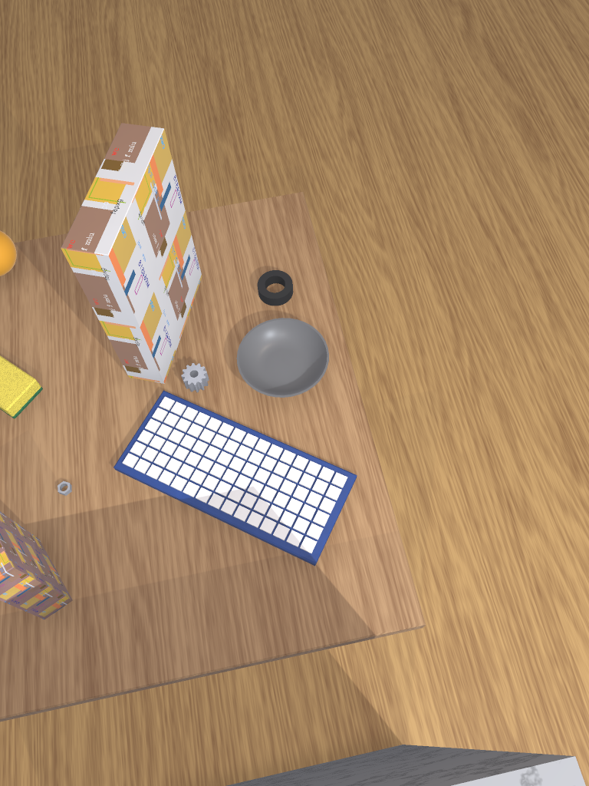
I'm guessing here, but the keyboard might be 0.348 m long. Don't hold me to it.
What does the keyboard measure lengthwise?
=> about 0.299 m
